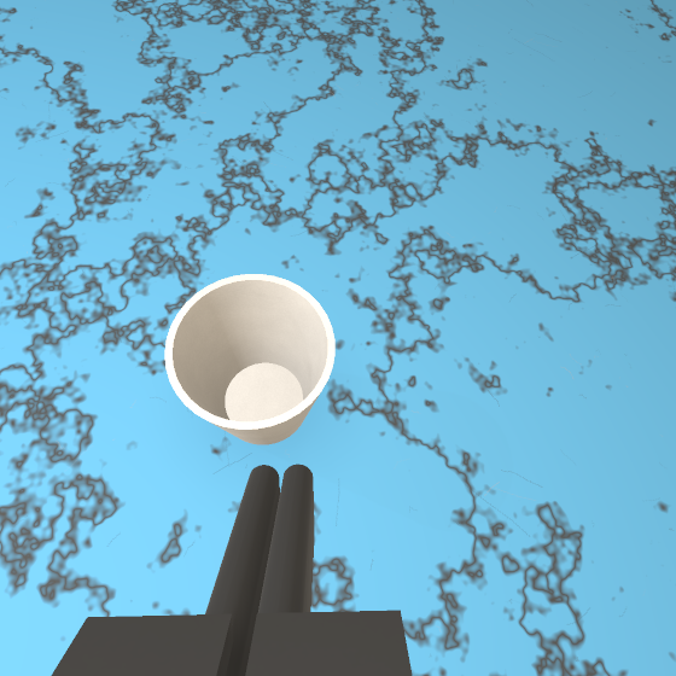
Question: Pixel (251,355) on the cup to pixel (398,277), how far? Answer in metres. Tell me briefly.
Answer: 0.105 m

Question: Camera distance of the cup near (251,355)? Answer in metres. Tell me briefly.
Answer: The camera is 0.266 m from the cup near (251,355).

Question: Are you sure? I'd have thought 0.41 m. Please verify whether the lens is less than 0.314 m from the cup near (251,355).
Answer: yes

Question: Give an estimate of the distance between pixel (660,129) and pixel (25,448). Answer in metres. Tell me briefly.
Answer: 0.471 m

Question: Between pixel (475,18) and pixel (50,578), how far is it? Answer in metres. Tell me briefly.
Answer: Looks like 0.488 m.

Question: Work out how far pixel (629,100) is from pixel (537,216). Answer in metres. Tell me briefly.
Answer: The distance is about 0.147 m.

